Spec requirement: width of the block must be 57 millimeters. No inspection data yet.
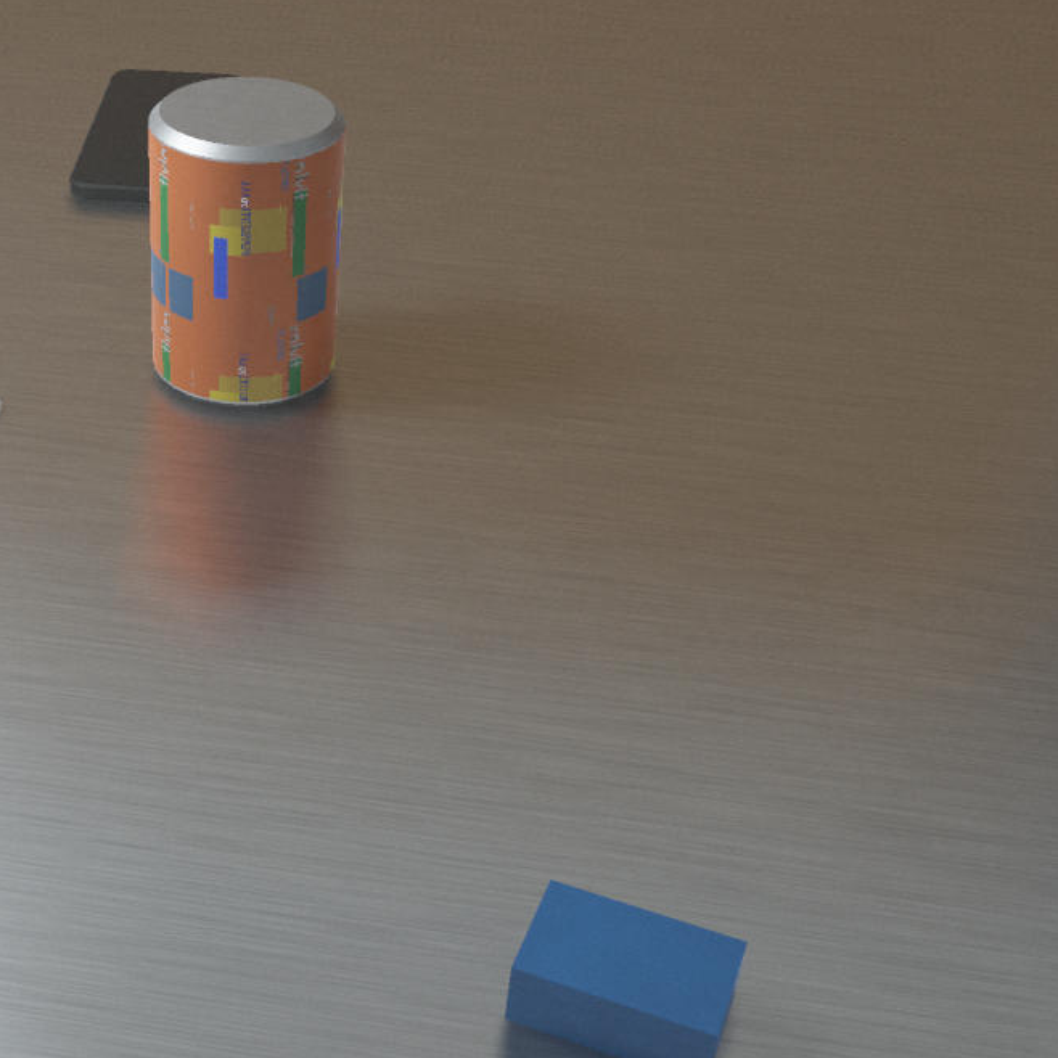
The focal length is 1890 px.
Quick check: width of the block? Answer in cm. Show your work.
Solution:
Depth ≈ 48.1 cm
Edges: (519, 949), (727, 1015)
Apparent span = √((727 - 519)² + (1015 - 949)²) = 218 px
True span = depth × apparent span / focal length = 48.1 × 218 / 1890 = 5.5 cm
